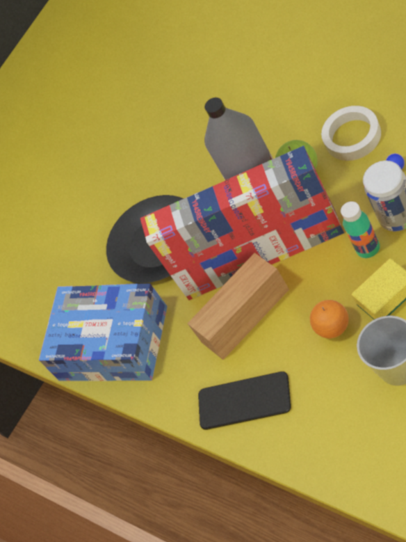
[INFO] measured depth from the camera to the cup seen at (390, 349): 6.7 feet
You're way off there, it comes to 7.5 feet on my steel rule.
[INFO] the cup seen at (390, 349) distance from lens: 7.5 feet
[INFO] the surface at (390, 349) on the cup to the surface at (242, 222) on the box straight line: 1.2 feet
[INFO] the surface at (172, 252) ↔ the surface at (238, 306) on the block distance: 0.5 feet
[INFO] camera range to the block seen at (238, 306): 7.8 feet
